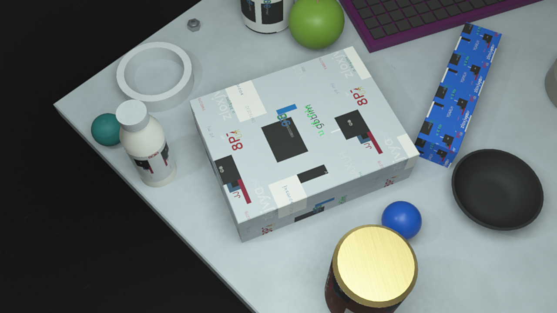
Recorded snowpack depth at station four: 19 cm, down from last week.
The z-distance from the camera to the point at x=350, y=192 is 57.7 cm.
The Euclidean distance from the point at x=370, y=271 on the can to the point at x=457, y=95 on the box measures 27.7 cm.
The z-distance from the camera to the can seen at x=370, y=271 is 44.8 cm.
